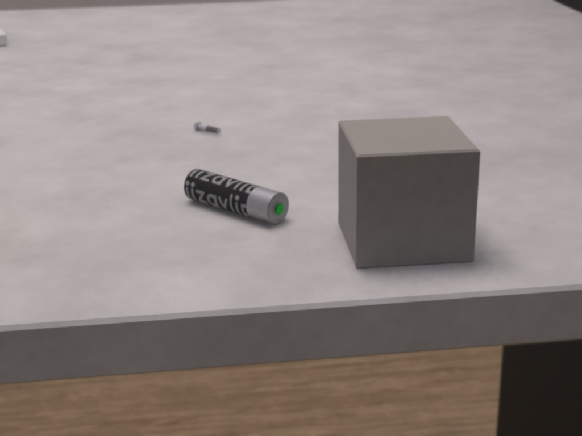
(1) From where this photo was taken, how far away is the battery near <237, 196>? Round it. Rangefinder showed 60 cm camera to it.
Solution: 60 cm
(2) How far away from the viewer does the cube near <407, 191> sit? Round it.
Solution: 52 cm
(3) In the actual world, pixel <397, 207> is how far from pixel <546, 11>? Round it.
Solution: 80 cm
